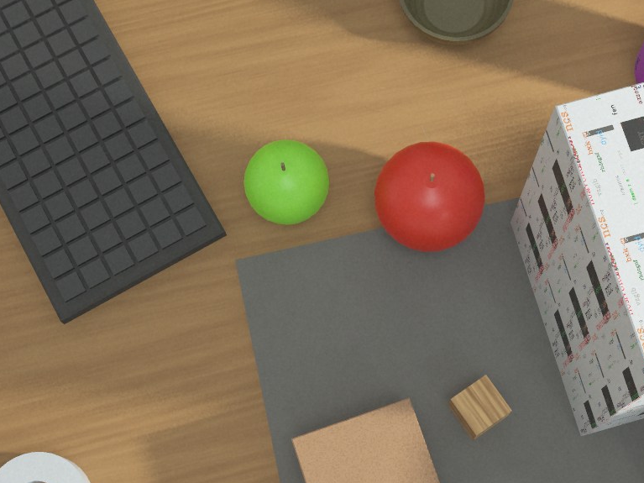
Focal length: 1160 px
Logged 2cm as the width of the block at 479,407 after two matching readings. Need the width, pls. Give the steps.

True size = 2.0 cm (your figure)
Answer: 2.0 cm
